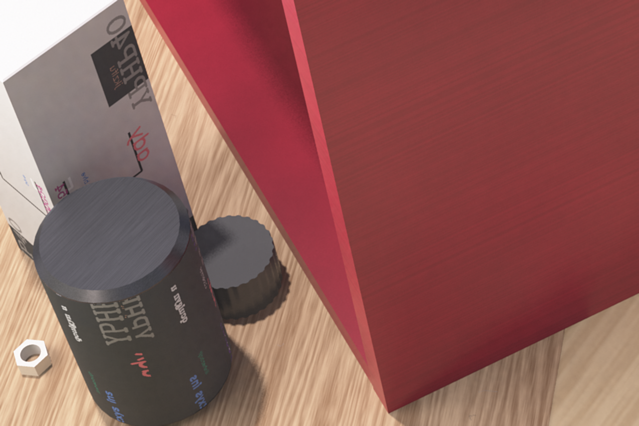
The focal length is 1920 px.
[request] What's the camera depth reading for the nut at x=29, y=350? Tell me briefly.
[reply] The camera depth at the nut at x=29, y=350 is 97.8 cm.
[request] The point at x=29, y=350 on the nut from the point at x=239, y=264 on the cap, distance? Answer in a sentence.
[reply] The straight-line distance between the point at x=29, y=350 on the nut and the point at x=239, y=264 on the cap is 11.7 cm.
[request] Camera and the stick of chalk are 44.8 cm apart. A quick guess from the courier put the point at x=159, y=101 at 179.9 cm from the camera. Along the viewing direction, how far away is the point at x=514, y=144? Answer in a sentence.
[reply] The range from the camera to the point at x=514, y=144 is 82.5 cm.
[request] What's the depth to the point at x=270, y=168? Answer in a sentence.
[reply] The camera is separated from the point at x=270, y=168 by 101.4 cm.
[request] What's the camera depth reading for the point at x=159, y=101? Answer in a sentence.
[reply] In camera coordinates, the point at x=159, y=101 has a depth of 108.1 cm.
